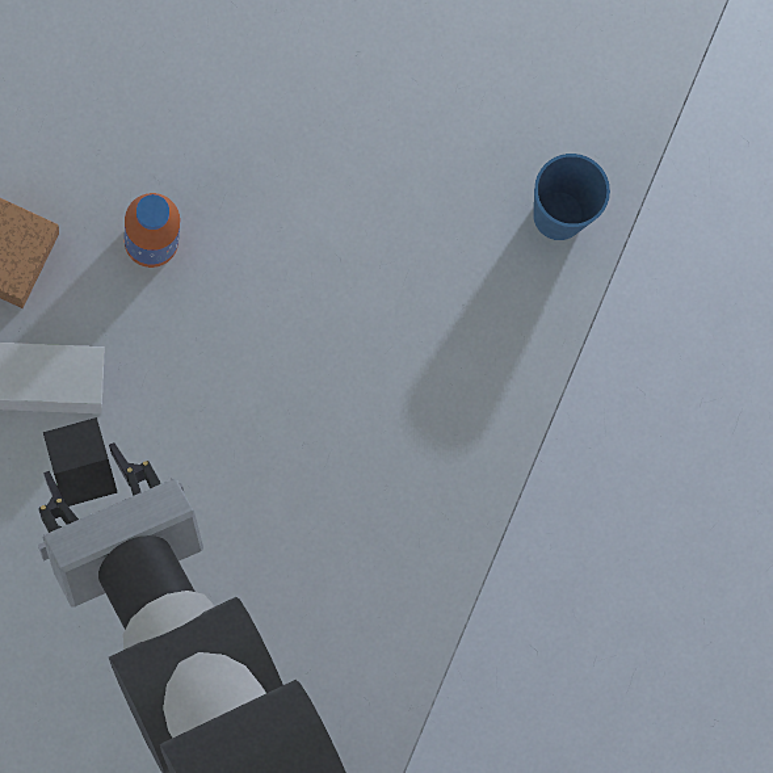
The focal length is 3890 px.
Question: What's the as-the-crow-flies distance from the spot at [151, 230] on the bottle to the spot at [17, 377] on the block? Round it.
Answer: 0.2 m

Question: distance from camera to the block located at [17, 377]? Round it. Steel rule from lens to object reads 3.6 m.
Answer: 3.6 m

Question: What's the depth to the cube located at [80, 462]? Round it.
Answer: 3.4 m

